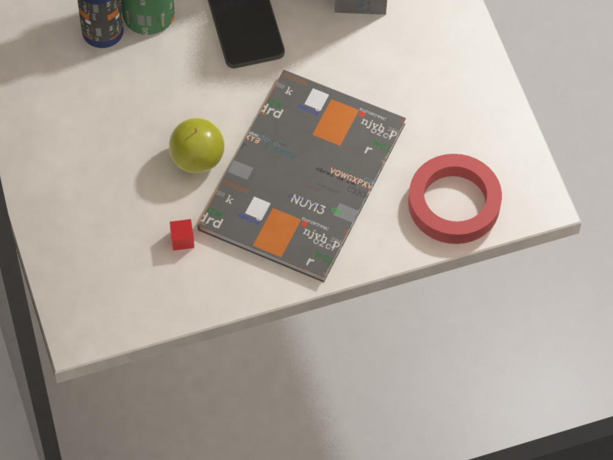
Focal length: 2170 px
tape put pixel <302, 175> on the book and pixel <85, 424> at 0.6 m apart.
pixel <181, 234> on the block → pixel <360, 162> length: 0.2 m.
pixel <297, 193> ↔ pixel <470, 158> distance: 0.2 m.
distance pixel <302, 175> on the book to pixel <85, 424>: 0.6 m.
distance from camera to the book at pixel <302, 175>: 2.2 m.
